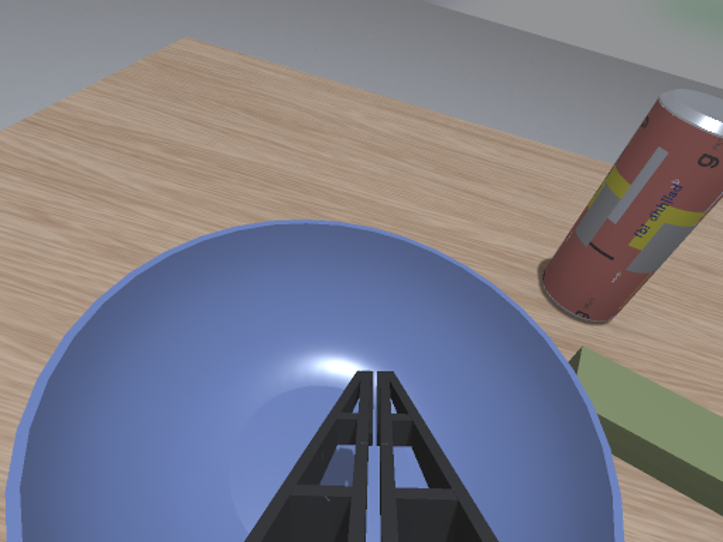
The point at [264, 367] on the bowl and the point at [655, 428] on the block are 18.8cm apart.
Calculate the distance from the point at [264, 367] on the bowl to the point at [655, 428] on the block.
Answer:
18.8cm
